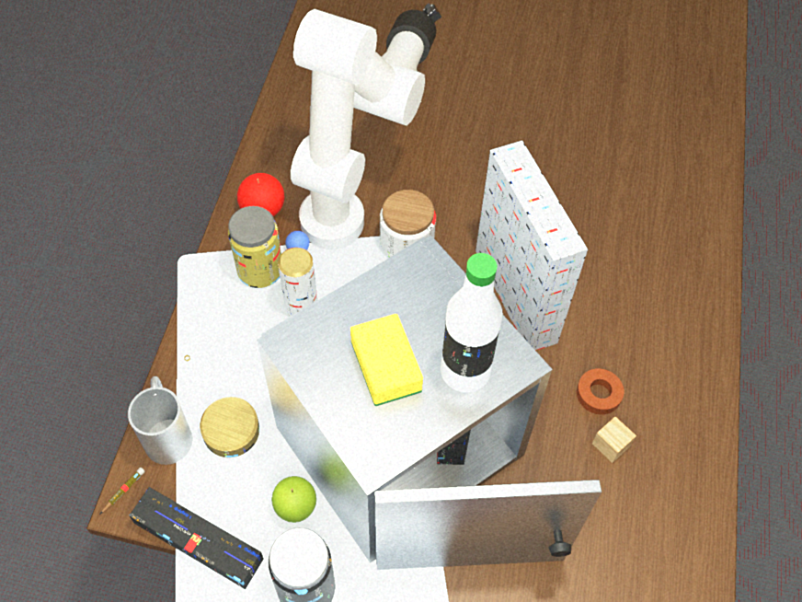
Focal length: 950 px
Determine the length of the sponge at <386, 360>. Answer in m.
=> 0.098 metres
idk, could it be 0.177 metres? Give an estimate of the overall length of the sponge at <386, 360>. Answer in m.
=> 0.098 metres
